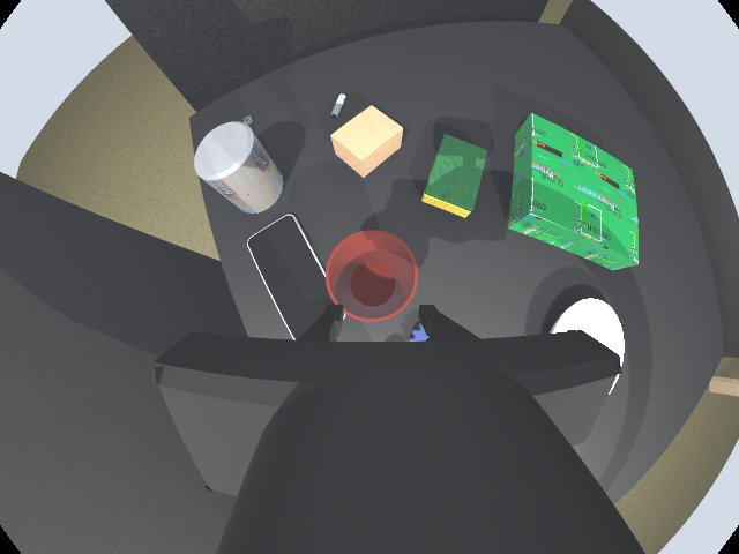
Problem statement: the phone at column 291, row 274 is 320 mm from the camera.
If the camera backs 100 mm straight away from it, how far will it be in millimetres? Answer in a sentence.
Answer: That comes to 420 mm.
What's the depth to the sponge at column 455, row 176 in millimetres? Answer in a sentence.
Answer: The depth is 309 mm.
